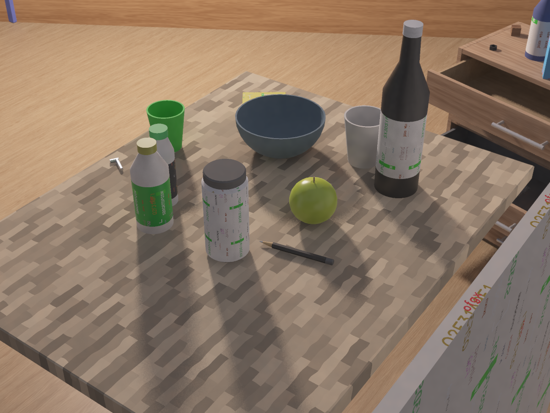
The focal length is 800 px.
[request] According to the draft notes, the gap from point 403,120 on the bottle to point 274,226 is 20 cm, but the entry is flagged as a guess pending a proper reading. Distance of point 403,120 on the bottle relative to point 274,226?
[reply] Approx. 26.9 cm.
